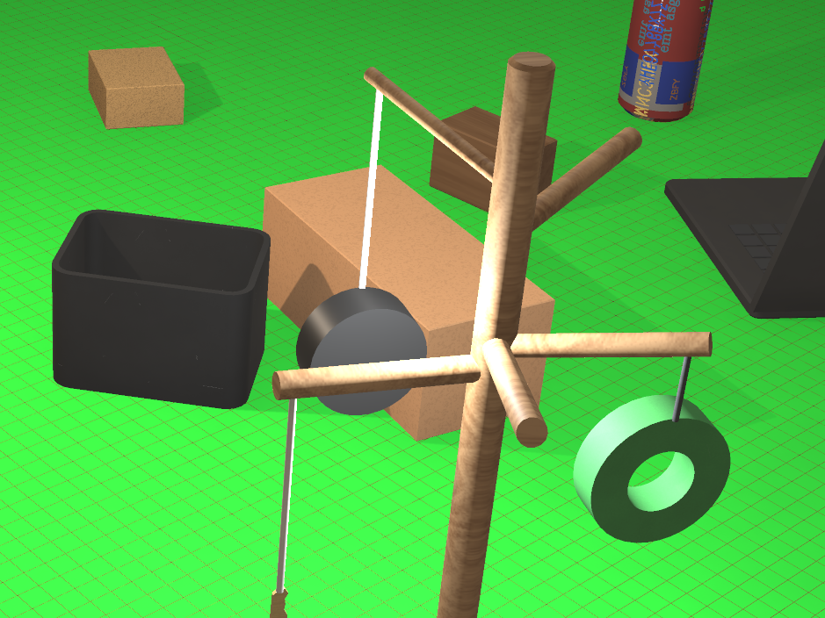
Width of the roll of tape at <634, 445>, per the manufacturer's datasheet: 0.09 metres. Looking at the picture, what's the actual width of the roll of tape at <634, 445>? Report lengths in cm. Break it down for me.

True size ≈ 9.0 cm, as given
No estimate is needed, so the answer is 9.0 cm.
